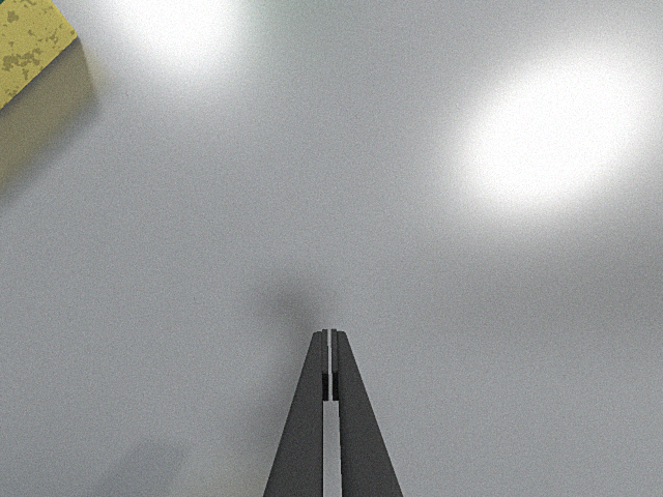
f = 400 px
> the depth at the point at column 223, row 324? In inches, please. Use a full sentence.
The point at column 223, row 324 has a depth from the camera of 6.8 inches.
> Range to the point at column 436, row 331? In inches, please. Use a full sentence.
The point at column 436, row 331 is at a depth of 7.1 inches.
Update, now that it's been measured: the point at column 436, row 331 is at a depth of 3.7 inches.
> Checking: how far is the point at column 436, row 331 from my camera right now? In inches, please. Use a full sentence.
Measured from the camera, the point at column 436, row 331 is 3.7 inches away.
